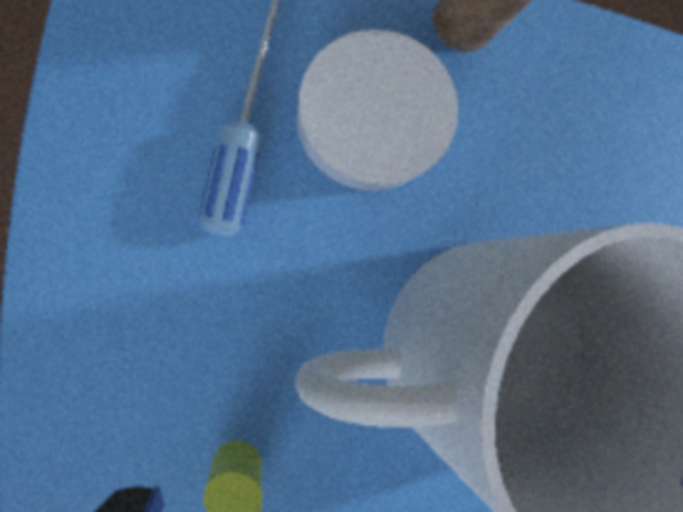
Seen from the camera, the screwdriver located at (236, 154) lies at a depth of 0.22 metres.
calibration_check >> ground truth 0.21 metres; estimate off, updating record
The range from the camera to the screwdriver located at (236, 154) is 0.21 metres.
